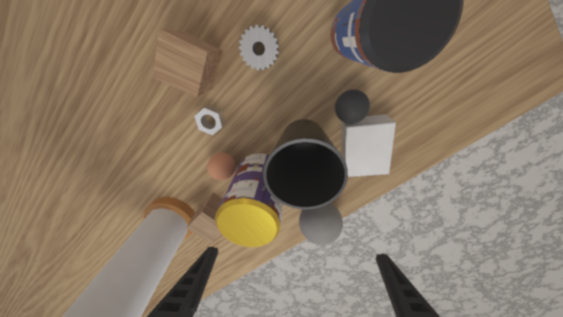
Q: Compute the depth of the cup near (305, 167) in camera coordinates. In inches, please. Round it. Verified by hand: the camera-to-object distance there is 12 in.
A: 12
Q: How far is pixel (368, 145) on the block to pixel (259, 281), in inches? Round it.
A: 66
